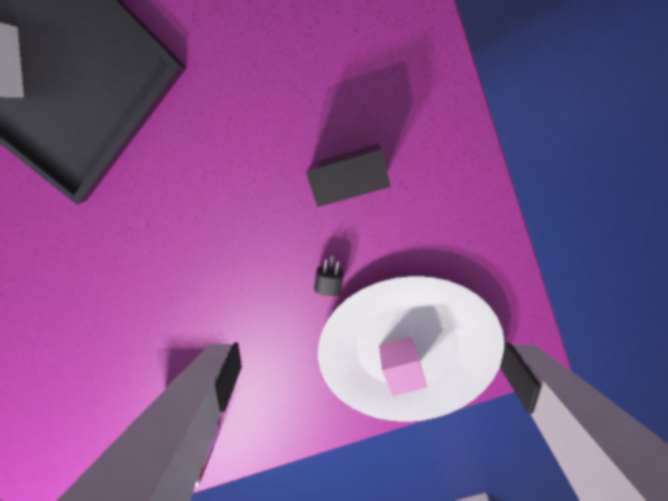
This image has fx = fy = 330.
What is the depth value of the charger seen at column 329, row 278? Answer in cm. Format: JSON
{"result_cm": 35.2}

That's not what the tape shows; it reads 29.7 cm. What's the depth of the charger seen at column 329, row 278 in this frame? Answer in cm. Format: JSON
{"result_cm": 29.7}

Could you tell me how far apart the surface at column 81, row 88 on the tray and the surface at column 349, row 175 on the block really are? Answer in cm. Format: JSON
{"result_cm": 22.4}

